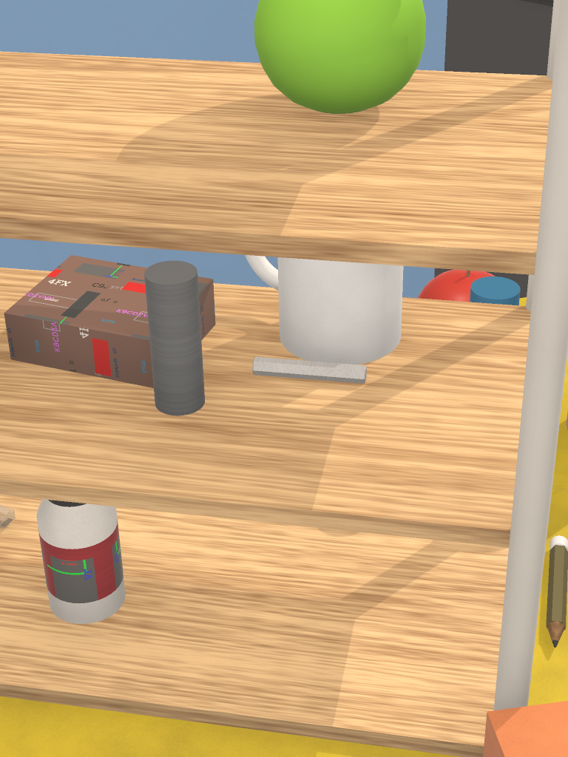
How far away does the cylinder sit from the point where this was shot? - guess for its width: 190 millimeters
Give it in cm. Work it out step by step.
Real span ≈ 2.5 cm
Edge pixels: (149, 340), (201, 336)
Span in the image = sqrt((201 - 149)^2 + (340 - 336)^2) = 52 px
Focal length ≈ 1310 px
Distance from the camera = focal length * real span / span in the image = 1310 * 2.5 / 52 = 63.0 cm
